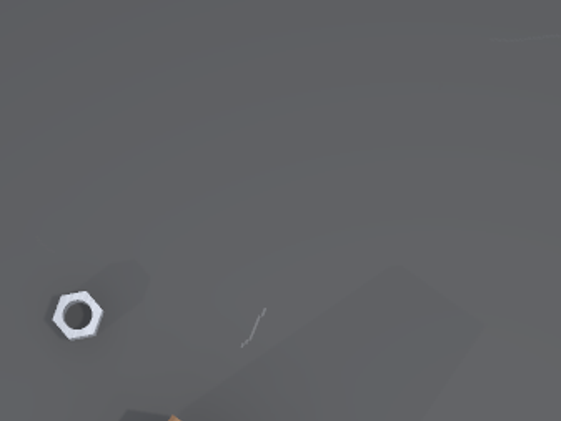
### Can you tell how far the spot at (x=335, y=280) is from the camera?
Approximately 0.307 metres.

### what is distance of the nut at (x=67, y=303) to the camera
Approximately 0.29 metres.

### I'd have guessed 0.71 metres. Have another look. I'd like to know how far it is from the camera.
Approximately 0.29 metres.

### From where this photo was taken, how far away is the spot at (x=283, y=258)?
Approximately 0.307 metres.

